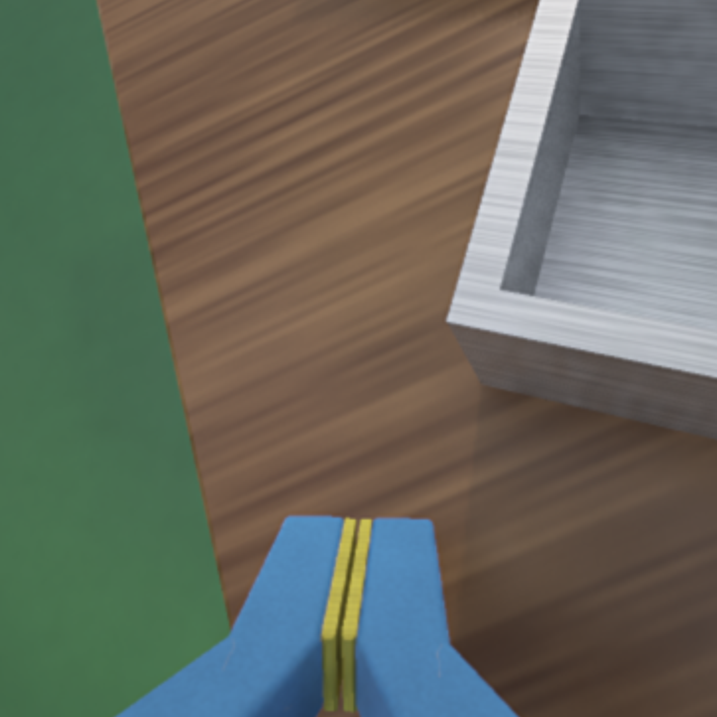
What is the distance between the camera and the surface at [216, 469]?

14.4 centimeters

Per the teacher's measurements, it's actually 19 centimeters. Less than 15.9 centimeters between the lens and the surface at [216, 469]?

no

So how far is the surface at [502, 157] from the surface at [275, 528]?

11.3 centimeters

